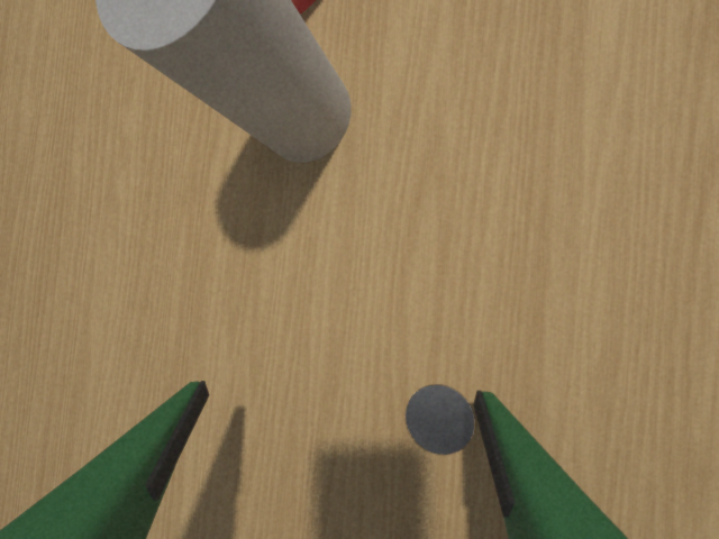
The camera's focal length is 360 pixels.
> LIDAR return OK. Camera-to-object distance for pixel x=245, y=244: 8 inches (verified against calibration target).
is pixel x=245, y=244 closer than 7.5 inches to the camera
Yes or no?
no
